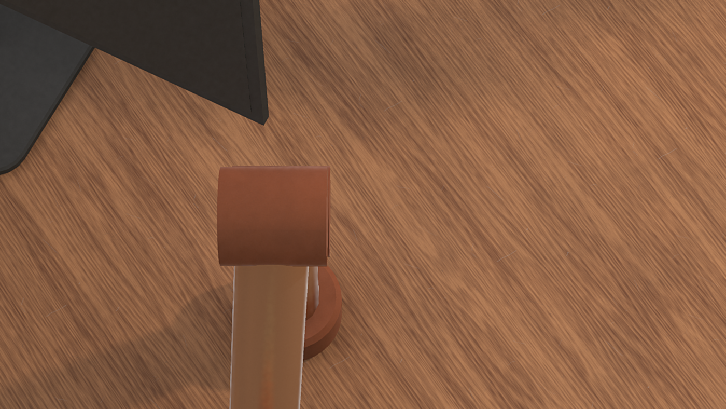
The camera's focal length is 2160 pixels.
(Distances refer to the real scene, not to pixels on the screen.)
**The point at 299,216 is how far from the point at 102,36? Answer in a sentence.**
My estimate is 0.31 m.

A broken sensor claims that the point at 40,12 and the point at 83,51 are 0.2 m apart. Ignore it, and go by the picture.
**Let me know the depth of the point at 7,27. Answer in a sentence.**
It's roughly 1.68 m from the lens.

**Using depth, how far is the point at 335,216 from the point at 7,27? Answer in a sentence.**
It comes to 0.3 m.

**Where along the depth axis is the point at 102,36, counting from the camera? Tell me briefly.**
1.51 m from the camera.

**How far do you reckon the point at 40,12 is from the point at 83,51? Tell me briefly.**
Somewhere around 0.14 m.

